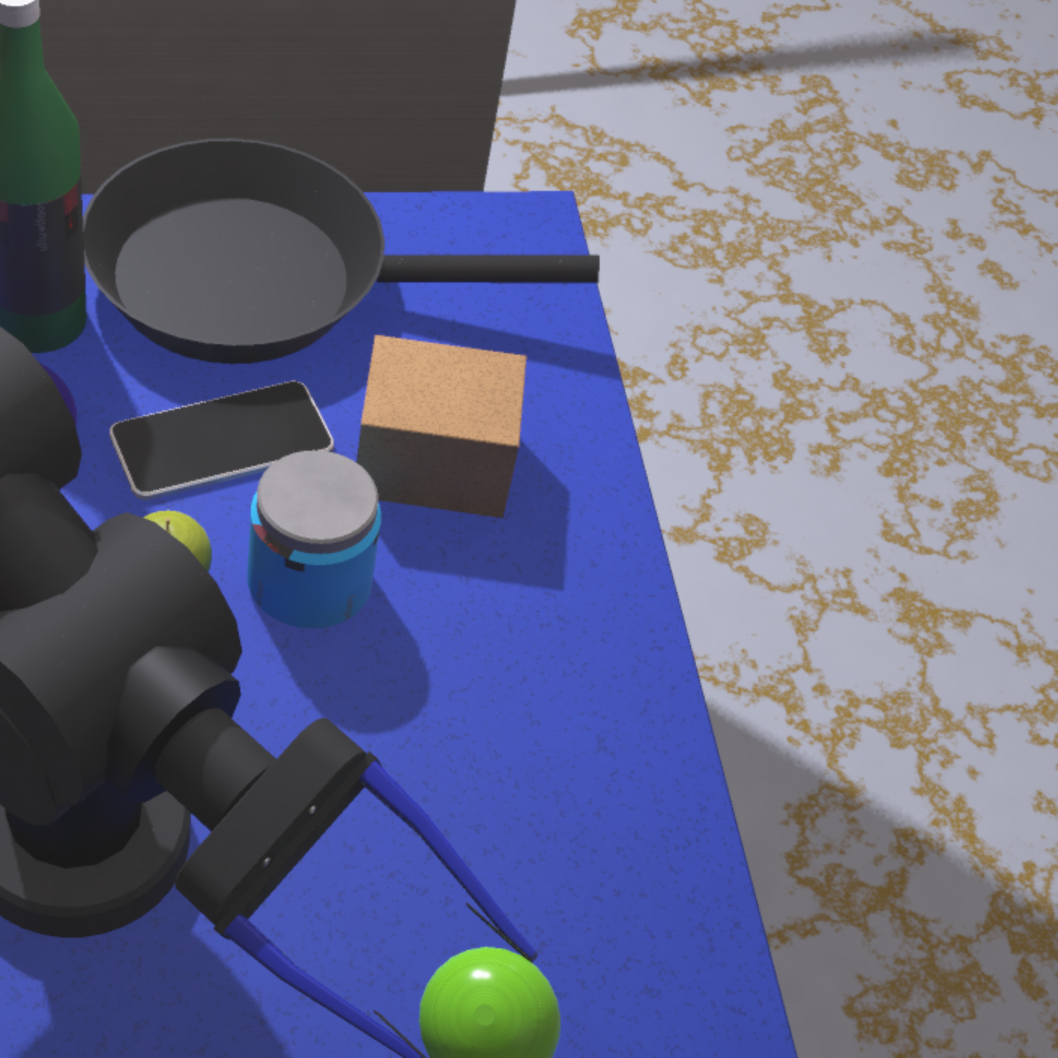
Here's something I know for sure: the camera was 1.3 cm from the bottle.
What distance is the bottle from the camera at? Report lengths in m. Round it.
About 1.3 m, going by the photo. Is 1.3 cm a typo?
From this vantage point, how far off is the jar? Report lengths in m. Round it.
1.2 m
